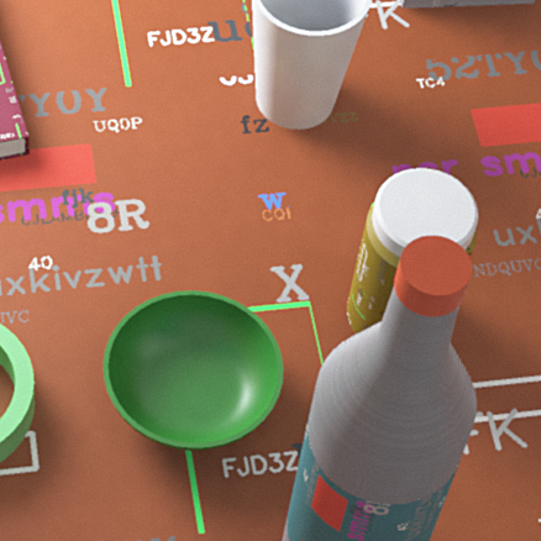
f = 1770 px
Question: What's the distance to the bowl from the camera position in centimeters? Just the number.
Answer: 104.5

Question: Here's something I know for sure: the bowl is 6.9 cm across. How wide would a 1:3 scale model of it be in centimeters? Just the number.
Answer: 2.3

